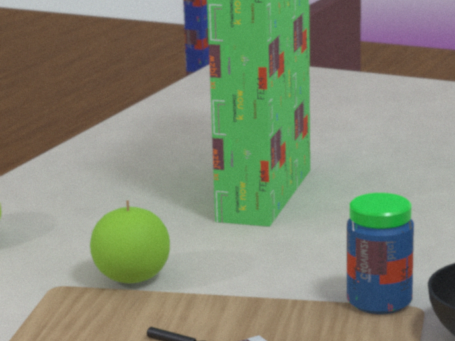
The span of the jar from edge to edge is 0.06 m.
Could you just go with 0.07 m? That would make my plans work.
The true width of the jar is 0.06 m.
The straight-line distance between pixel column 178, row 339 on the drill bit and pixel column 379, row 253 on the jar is 0.19 m.
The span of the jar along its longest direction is 0.11 m.
